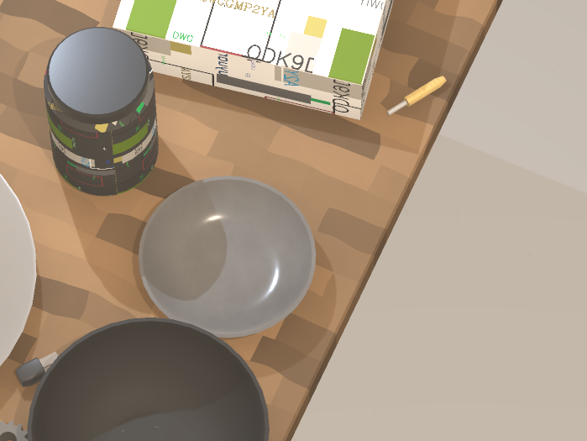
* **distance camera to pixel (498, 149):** 362 cm
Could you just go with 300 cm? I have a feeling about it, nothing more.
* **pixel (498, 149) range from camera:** 362 cm
